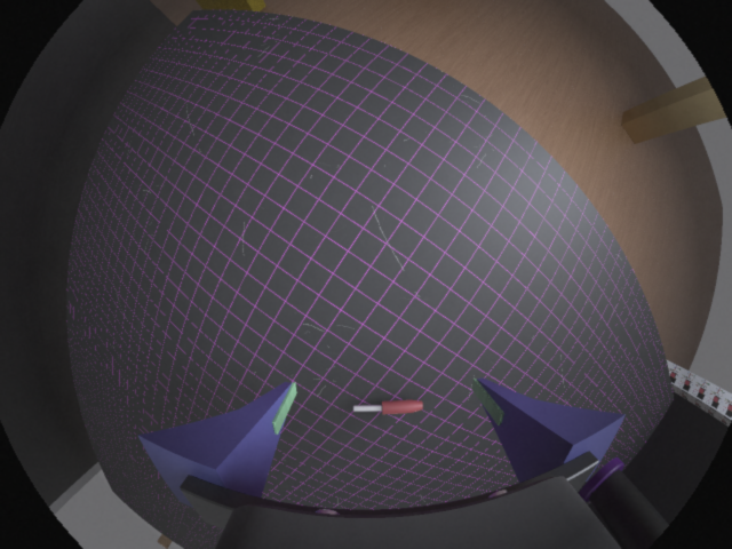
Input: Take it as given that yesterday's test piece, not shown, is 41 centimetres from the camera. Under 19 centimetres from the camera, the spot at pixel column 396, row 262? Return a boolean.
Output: True
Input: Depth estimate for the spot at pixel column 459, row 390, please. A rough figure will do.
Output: Approx. 14 centimetres
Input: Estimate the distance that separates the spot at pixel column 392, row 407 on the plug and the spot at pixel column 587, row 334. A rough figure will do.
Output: Approx. 16 centimetres
